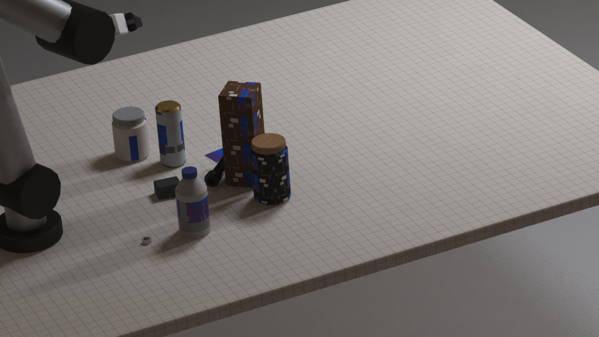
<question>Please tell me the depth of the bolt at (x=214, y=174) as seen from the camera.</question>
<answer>About 4.44 m</answer>
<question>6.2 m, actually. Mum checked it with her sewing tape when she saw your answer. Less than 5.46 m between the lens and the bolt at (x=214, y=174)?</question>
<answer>No</answer>
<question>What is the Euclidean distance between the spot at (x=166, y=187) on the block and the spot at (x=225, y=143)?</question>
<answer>About 0.21 m</answer>
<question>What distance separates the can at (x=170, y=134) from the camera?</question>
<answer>About 6.28 m</answer>
